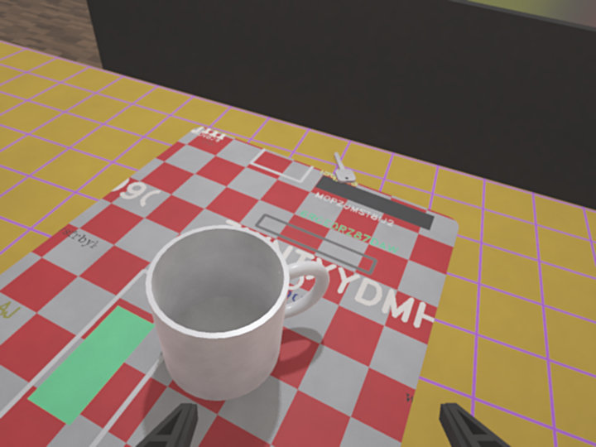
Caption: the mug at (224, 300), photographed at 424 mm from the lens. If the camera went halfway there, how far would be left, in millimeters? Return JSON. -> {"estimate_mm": 212}
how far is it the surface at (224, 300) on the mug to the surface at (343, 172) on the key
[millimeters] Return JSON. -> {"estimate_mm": 275}
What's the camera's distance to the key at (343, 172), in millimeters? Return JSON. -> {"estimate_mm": 601}
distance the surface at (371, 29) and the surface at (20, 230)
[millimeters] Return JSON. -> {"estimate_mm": 695}
